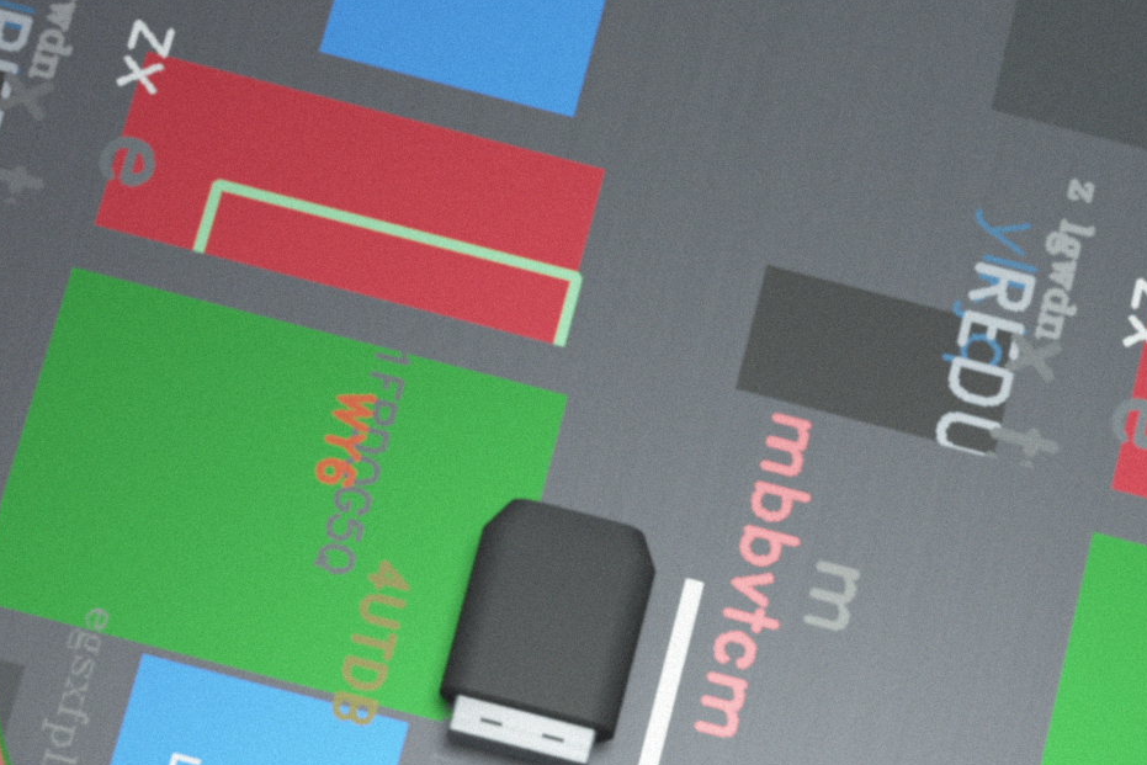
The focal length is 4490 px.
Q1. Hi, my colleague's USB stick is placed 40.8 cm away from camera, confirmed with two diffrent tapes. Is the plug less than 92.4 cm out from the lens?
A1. yep

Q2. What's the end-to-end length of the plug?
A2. 4.5 cm

